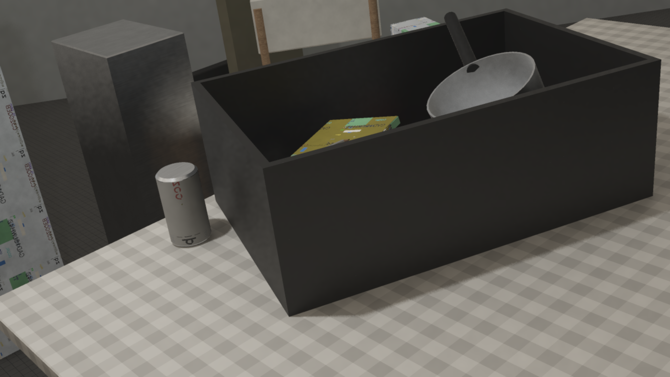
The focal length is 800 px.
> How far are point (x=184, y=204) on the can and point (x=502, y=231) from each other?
0.482 meters
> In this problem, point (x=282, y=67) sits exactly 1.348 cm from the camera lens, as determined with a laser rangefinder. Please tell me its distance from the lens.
1.348 cm can't be right. It looks like about 1.348 meters.
